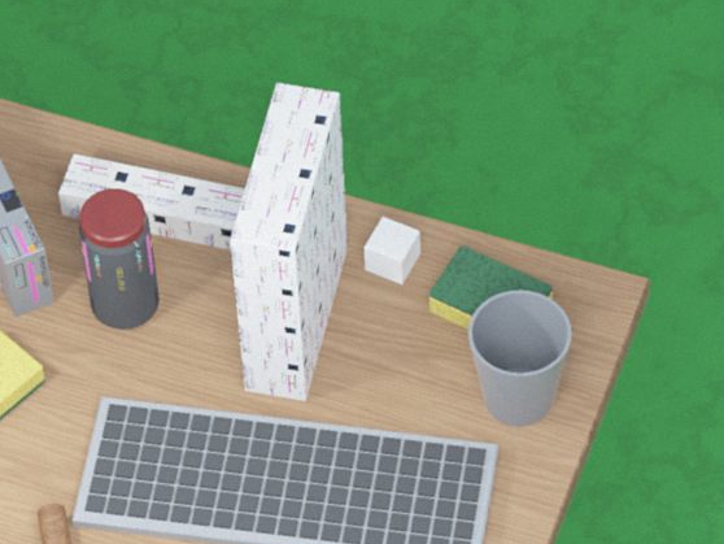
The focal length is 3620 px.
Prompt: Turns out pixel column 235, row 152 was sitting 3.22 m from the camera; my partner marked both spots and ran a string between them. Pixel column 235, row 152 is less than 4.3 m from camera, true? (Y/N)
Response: Y.

